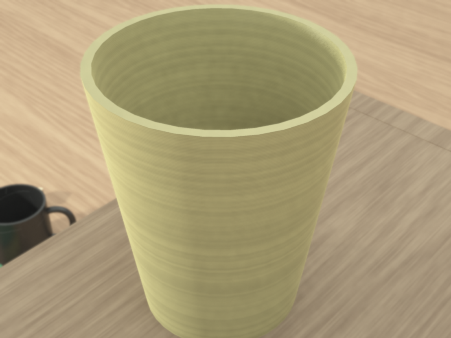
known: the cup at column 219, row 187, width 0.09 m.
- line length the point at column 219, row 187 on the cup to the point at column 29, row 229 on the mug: 1.07 m
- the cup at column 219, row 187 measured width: 0.09 m
